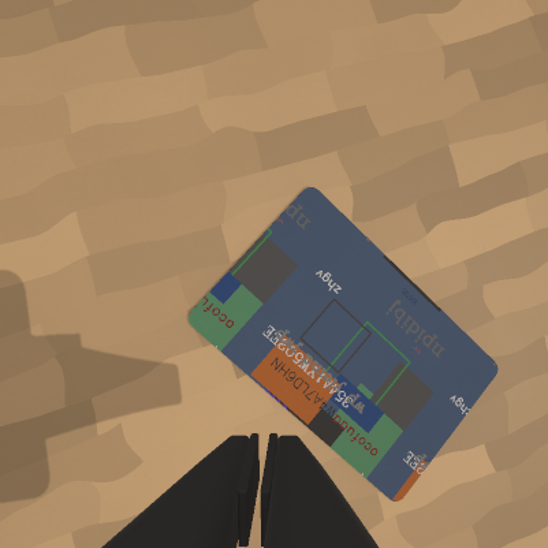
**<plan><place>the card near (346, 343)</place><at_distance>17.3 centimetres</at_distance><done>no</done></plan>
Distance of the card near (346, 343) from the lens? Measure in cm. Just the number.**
15.4

